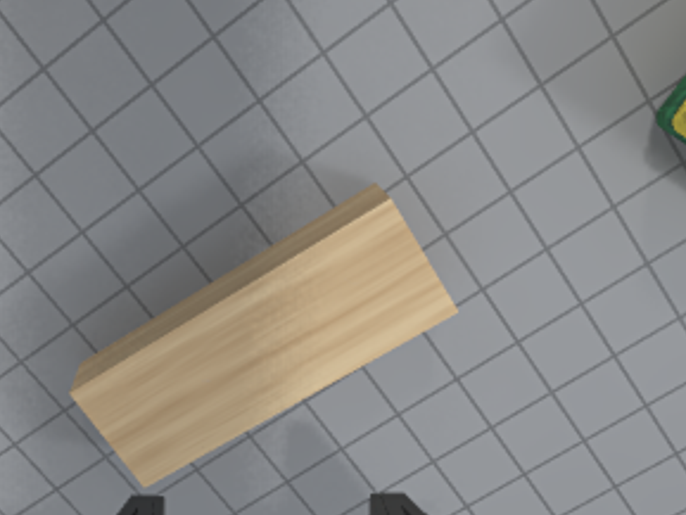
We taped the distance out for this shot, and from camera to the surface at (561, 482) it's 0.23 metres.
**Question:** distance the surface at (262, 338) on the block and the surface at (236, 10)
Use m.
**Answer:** I get 0.078 metres.

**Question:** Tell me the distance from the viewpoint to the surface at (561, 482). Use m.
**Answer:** The depth is 0.23 metres.

